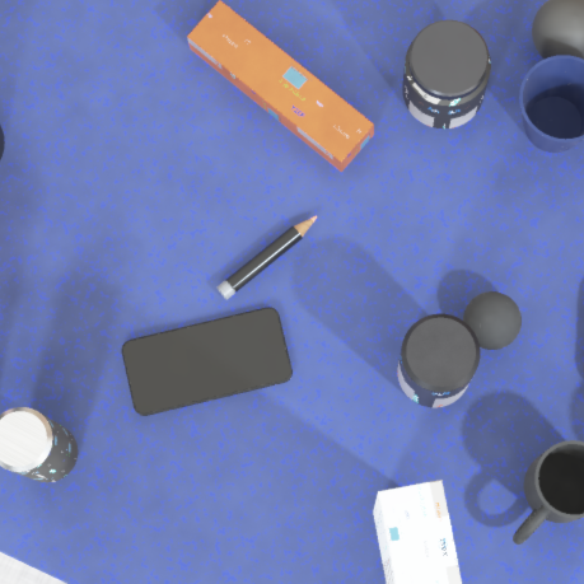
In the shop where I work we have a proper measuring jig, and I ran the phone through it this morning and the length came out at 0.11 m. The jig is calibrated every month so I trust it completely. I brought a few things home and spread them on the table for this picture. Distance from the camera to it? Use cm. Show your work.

Physical size = 11.0 cm (your figure)
Edge pixels: (127, 380), (285, 342)
Apparent size = sqrt((285 - 127)^2 + (380 - 342)^2) = 163 px
Focal length ≈ 1620 px
Distance from the camera = focal length * physical size / apparent size = 1620 * 11.0 / 163 = 109.3 cm
